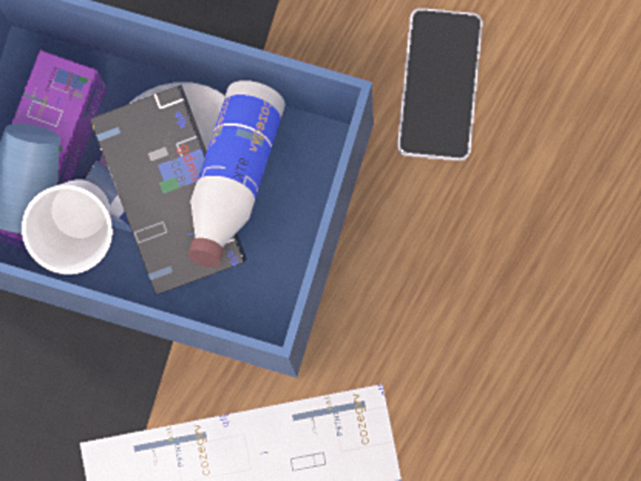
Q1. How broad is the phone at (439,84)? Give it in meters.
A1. The phone at (439,84): about 0.07 m.

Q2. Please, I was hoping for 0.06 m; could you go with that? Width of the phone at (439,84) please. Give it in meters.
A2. Roughly 0.07 m.

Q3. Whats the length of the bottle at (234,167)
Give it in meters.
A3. My estimate is 0.18 m.

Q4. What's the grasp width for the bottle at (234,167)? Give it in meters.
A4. I'd put it at 0.05 m.

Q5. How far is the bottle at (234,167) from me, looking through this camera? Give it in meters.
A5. Roughly 2.51 m.

